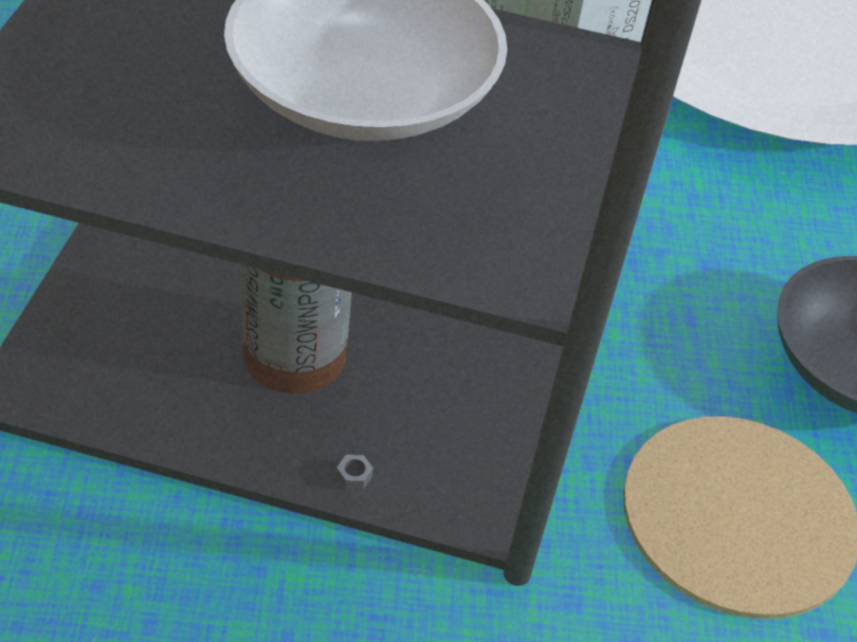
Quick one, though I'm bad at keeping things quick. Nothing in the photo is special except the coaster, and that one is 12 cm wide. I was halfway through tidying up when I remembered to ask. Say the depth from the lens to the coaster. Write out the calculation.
Physical size ≈ 12.0 cm (from the question)
Opposite edges: (634, 458), (847, 577)
Size in pixels = √((847 − 634)² + (577 − 458)²) = 244 px
Focal length ≈ 1340 px
Distance = focal length × physical size ÷ size in pixels = 1340 × 12.0 ÷ 244 = 65.9 cm
